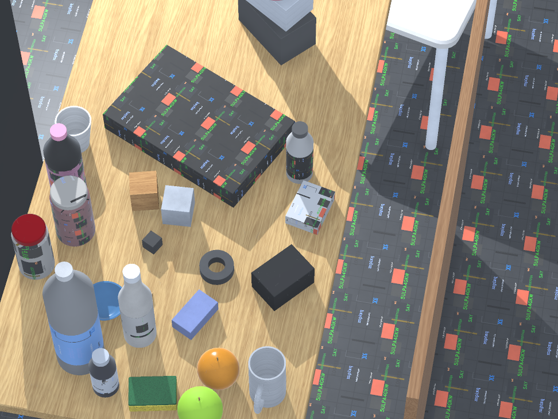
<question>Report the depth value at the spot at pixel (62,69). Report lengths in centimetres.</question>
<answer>492</answer>
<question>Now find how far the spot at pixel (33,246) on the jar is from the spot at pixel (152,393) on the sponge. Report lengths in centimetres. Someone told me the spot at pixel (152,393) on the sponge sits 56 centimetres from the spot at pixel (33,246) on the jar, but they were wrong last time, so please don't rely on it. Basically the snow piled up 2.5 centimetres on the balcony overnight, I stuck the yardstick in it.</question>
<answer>34</answer>
